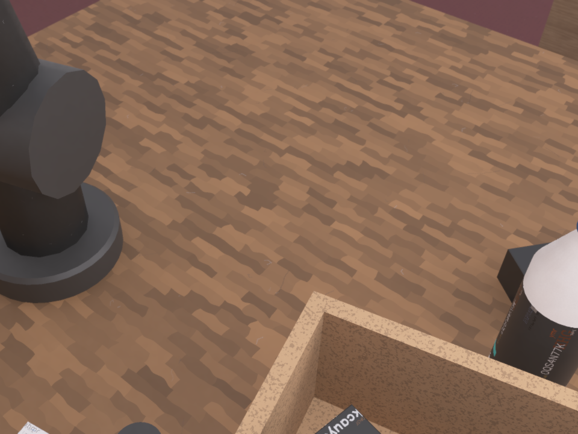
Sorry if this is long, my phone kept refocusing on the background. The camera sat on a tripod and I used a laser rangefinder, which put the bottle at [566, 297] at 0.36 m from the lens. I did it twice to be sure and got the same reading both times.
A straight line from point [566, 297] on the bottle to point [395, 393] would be 0.11 m long.
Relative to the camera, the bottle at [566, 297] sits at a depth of 0.36 m.
